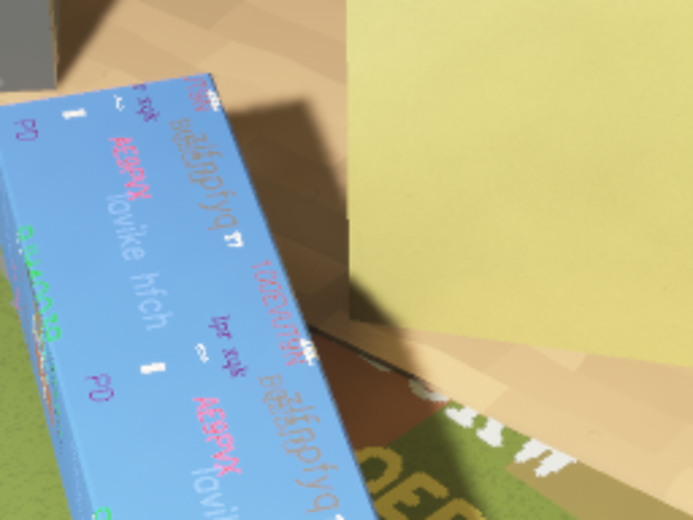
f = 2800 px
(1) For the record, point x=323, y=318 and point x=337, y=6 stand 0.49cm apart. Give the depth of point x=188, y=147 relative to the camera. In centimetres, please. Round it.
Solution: 52cm
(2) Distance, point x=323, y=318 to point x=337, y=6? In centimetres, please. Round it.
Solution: It looks closer to 10cm, so I'd double-check that 0.49cm.
